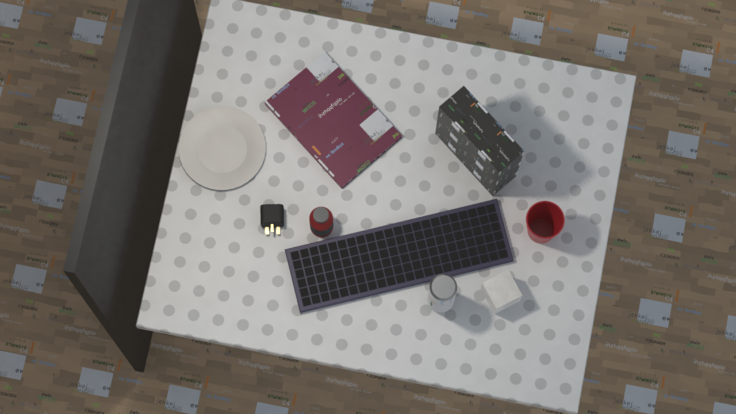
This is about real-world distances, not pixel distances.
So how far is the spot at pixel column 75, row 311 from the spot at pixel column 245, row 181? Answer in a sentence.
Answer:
Going straight from the spot at pixel column 75, row 311 to the spot at pixel column 245, row 181 covers 76 centimetres.
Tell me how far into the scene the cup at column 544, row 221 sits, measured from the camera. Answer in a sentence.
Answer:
The camera sees the cup at column 544, row 221 at a depth of 392 centimetres.
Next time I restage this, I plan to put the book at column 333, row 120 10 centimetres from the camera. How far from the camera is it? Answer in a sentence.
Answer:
The z-distance from the camera to the book at column 333, row 120 is 395 centimetres.
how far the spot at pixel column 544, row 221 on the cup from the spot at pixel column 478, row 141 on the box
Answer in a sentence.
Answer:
Going straight from the spot at pixel column 544, row 221 on the cup to the spot at pixel column 478, row 141 on the box covers 26 centimetres.
